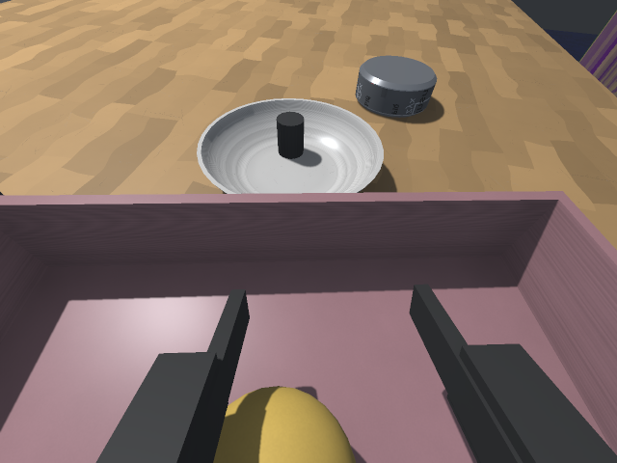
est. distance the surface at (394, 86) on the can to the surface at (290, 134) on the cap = 13.4 centimetres
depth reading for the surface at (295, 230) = 15.4 centimetres
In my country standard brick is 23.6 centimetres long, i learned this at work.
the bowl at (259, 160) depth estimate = 24.2 centimetres
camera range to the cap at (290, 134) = 22.6 centimetres
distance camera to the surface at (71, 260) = 16.6 centimetres
